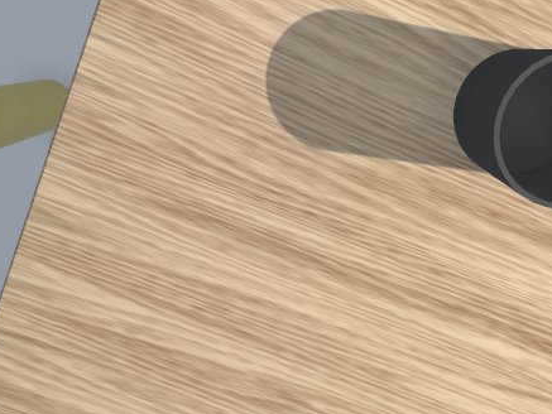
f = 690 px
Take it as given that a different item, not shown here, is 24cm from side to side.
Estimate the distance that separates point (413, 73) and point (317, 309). 16.8cm
